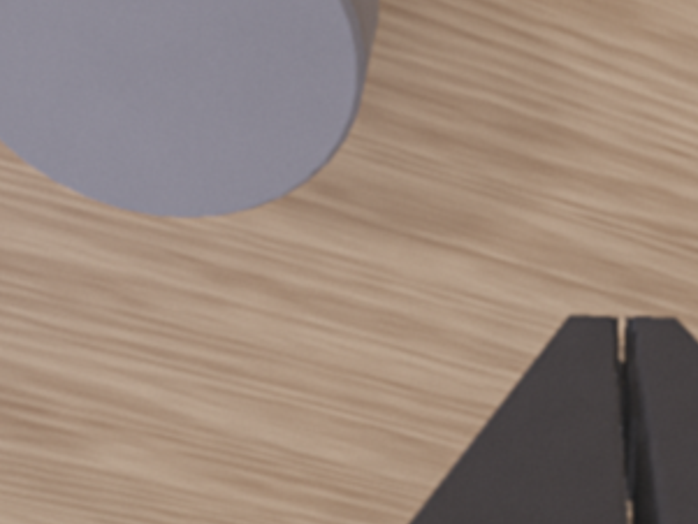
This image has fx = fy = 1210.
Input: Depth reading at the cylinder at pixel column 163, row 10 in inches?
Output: 6.7
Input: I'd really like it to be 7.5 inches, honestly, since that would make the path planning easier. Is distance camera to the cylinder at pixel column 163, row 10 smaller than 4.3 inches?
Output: no
